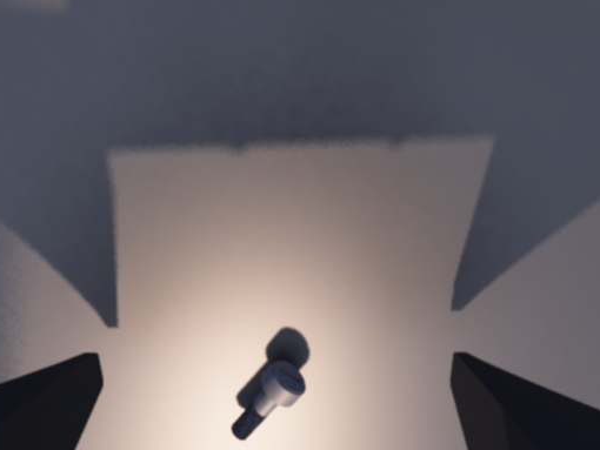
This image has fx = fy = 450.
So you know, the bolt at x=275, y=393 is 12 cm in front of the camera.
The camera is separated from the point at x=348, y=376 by 13.2 cm.
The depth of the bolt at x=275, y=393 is 12 cm.
